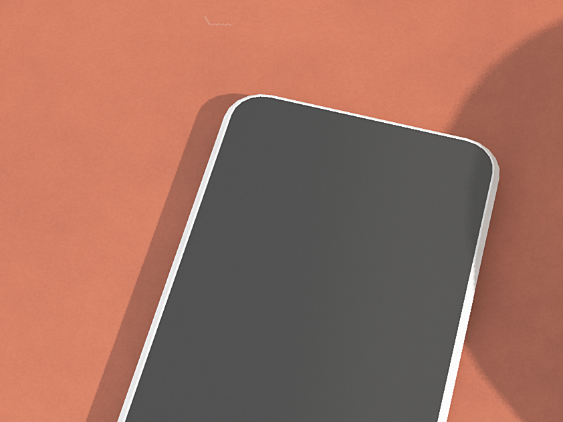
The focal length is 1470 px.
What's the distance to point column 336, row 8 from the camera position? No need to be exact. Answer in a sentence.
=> Along the camera's viewing axis, point column 336, row 8 is 41 cm out.
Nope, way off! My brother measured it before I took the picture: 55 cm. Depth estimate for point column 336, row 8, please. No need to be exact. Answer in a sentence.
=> Seen from the camera, point column 336, row 8 lies at a depth of 55 cm.
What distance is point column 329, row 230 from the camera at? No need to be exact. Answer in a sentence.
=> The z-distance from the camera to point column 329, row 230 is 48 cm.
